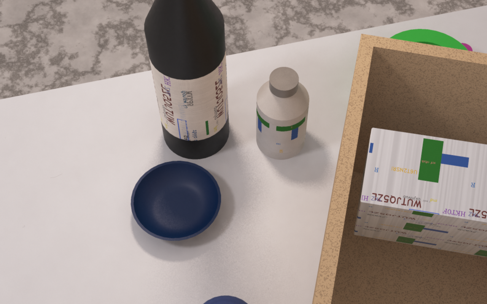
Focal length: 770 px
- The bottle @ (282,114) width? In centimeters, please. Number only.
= 5.4
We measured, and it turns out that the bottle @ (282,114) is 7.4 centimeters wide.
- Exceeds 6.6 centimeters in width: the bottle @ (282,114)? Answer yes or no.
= Yes.
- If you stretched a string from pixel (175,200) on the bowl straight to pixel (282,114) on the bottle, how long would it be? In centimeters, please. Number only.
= 20.8
